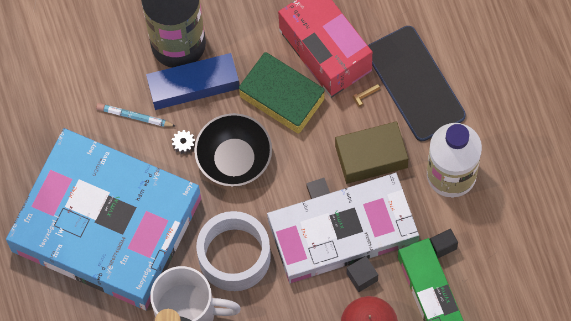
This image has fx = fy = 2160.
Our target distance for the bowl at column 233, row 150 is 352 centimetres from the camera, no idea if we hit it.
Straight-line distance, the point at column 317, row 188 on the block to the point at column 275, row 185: 6 centimetres.
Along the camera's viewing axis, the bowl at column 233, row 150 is 292 centimetres out.
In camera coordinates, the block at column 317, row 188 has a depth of 289 centimetres.
